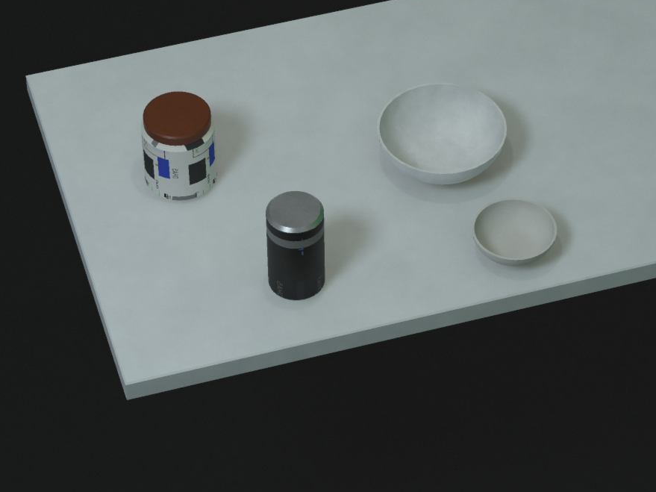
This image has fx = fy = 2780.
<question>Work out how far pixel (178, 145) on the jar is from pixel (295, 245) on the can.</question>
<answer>0.22 m.</answer>
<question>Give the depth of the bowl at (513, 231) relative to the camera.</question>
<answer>3.28 m.</answer>
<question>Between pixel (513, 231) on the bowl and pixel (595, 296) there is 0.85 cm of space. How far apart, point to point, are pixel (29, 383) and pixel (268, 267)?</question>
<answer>0.89 m.</answer>
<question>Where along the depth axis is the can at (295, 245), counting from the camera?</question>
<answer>3.14 m.</answer>
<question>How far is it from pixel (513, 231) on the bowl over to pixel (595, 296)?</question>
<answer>About 0.85 m, going by the photo. Is 0.85 cm a typo?</answer>
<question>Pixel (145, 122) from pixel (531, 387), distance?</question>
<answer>0.95 m.</answer>
